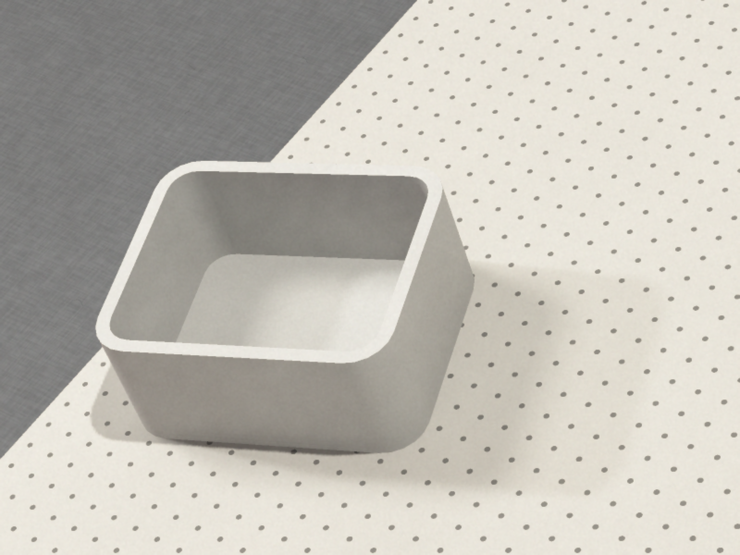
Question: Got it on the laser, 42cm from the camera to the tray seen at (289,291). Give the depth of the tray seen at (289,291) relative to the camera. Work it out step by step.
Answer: Distance = 42.0 cm (your figure)
No estimate is needed, so the answer is 42.0 cm.
